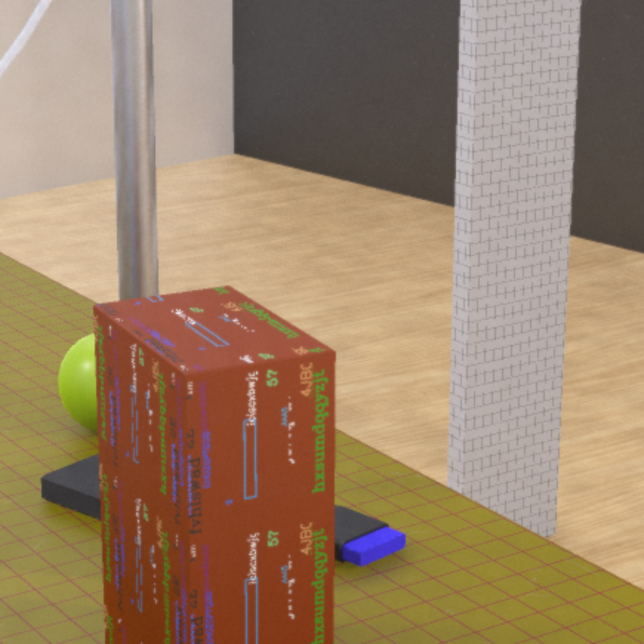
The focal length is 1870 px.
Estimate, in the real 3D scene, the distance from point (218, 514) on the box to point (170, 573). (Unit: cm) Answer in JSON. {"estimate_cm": 3.7}
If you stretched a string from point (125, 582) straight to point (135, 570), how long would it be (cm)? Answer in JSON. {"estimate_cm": 1.6}
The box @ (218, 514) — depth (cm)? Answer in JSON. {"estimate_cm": 69.9}
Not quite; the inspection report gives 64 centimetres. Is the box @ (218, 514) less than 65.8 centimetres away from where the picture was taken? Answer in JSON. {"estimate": true}
